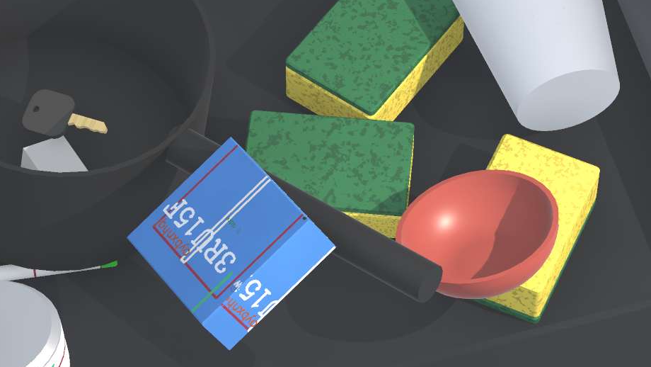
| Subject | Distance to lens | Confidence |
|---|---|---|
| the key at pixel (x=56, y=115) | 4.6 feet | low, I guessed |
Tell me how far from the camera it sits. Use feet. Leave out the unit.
5.7
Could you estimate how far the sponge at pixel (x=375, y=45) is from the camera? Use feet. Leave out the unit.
5.8
